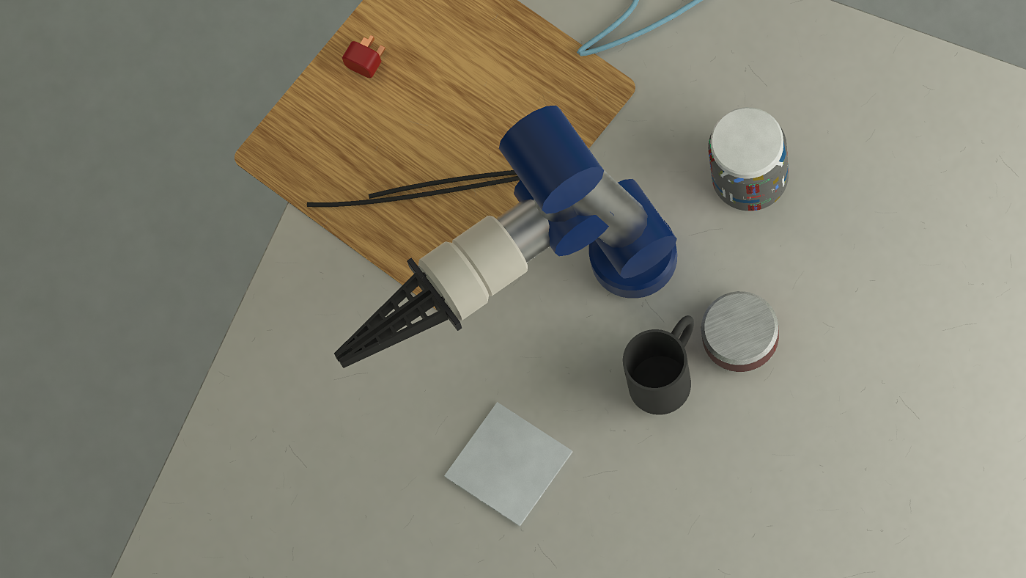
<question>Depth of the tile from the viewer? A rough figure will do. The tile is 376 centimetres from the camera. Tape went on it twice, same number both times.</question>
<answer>376 centimetres</answer>
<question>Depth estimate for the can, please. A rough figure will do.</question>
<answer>375 centimetres</answer>
